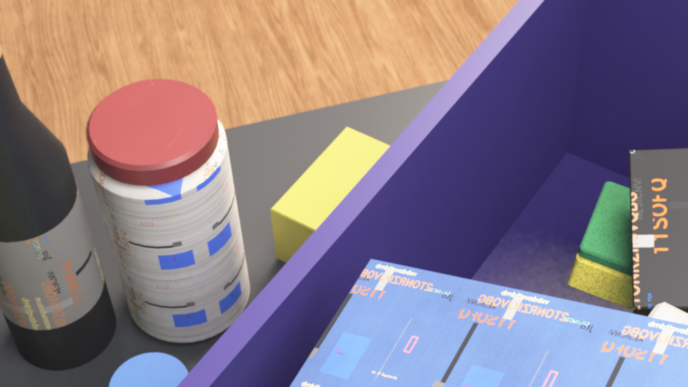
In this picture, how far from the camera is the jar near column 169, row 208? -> ~631 millimetres
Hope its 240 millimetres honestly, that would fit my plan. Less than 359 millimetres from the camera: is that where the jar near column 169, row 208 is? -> No
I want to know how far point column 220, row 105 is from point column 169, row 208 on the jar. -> ~1112 millimetres
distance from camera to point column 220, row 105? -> ~1732 millimetres
